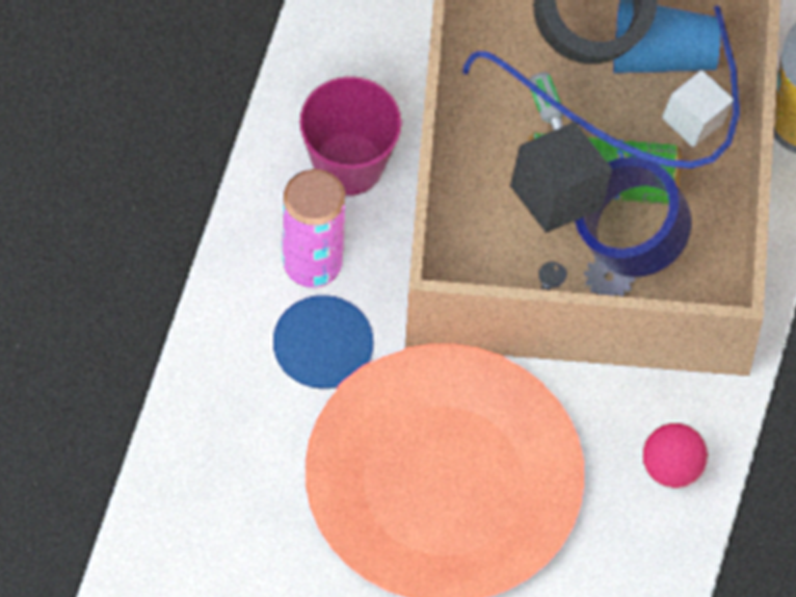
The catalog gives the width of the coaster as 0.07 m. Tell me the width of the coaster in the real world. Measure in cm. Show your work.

Actual size = 7.0 cm (as stated)
No estimate is needed, so the answer is 7.0 cm.
